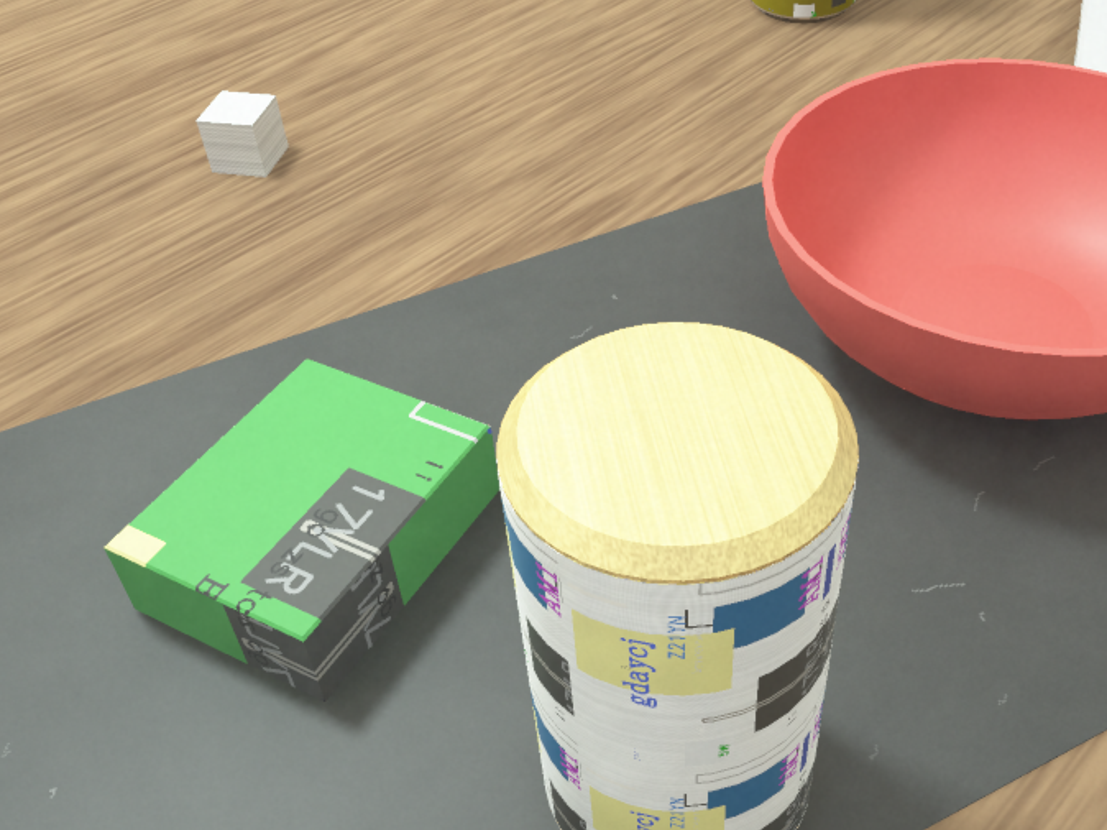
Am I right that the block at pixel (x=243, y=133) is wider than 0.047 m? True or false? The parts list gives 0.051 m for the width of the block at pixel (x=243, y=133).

true

